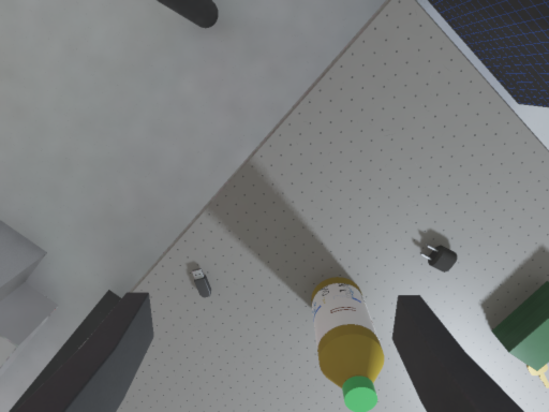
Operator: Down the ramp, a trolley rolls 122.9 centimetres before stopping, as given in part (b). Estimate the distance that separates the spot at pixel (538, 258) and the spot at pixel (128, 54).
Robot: approximately 128.8 centimetres
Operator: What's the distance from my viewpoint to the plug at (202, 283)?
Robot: approximately 46 centimetres
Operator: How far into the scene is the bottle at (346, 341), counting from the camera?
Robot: approximately 35.7 centimetres
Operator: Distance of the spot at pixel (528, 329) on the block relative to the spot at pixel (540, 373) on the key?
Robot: approximately 11.9 centimetres
